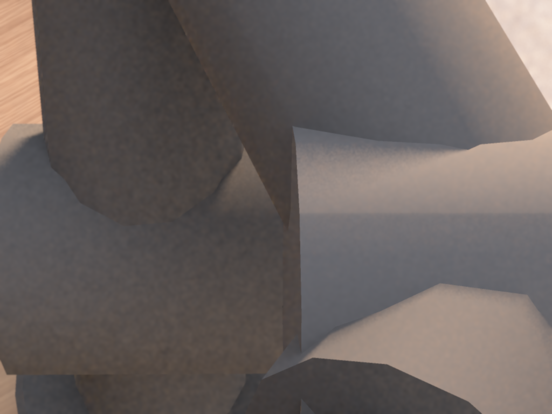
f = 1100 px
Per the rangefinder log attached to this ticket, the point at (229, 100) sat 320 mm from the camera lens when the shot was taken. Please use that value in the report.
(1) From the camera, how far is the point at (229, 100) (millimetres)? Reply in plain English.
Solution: The range from the camera to the point at (229, 100) is 320 mm.
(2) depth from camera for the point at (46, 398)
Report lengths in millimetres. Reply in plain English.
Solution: In camera coordinates, the point at (46, 398) has a depth of 528 mm.
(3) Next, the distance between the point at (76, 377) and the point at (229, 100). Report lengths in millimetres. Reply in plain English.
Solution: Between the point at (76, 377) and the point at (229, 100), the distance is 244 mm.
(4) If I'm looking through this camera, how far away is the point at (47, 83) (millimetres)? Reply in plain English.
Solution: Measured from the camera, the point at (47, 83) is 419 mm away.
